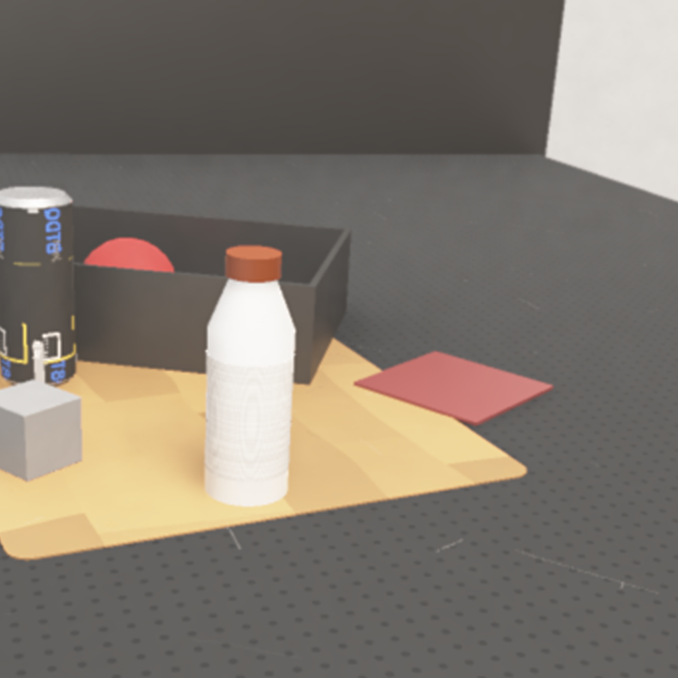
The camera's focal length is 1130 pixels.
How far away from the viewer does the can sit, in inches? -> 30.2
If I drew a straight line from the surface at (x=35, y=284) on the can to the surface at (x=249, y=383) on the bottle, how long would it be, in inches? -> 8.9
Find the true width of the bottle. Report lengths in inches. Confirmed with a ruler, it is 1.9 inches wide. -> 1.9
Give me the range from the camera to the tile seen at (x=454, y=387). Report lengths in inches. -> 33.6
